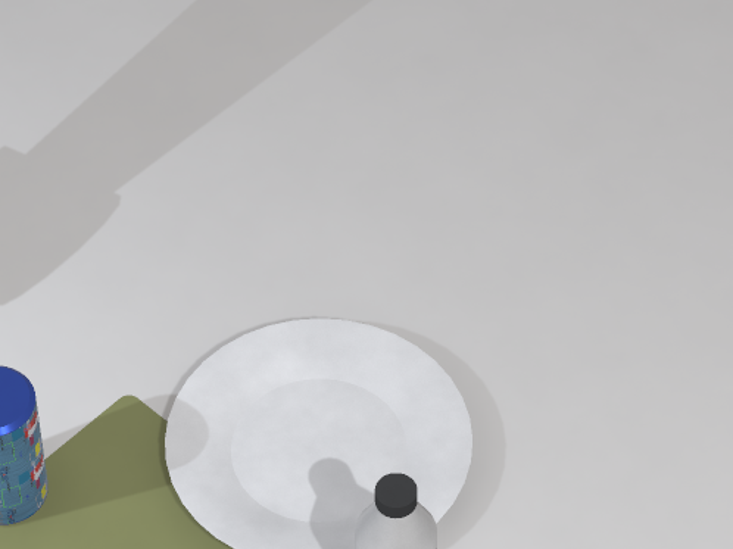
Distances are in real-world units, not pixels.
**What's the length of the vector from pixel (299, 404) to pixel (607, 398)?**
0.24 m

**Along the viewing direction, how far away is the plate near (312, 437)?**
2.48 m

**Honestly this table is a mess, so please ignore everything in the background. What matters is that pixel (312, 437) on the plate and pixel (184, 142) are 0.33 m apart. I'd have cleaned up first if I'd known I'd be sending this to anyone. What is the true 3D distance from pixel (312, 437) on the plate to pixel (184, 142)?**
0.33 m

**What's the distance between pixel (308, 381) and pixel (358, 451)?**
0.08 m

